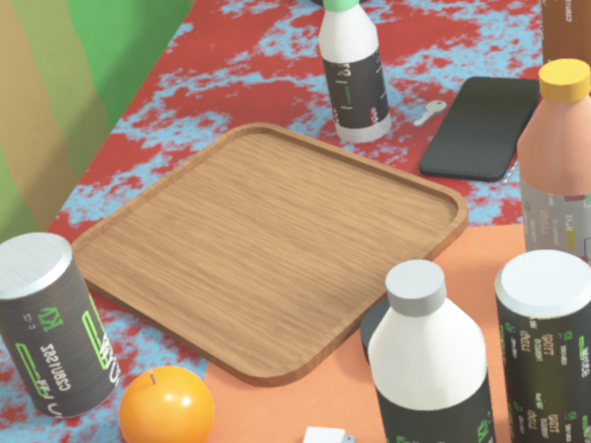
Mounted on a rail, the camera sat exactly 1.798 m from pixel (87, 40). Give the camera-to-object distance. 1.798 m
